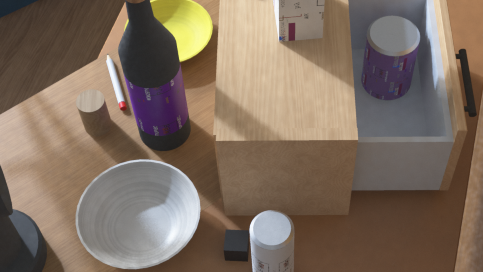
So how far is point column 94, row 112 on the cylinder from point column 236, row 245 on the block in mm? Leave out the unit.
285
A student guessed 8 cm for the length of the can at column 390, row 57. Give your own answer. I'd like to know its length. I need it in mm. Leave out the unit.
125
